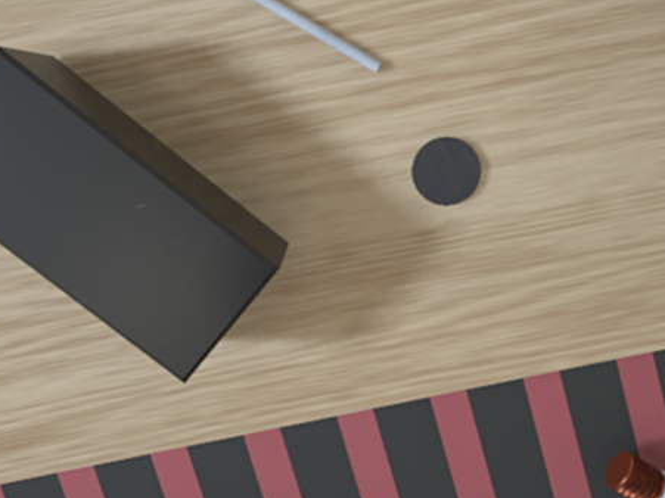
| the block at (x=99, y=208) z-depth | 17.7 cm |
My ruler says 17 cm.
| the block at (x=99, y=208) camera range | 17 cm |
